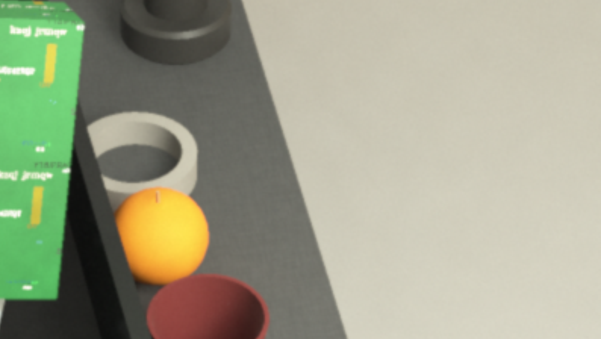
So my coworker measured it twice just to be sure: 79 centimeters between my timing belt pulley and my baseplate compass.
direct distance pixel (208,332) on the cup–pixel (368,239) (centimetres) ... 115.9
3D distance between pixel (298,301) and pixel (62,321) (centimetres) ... 17.5
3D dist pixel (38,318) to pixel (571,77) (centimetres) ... 153.8
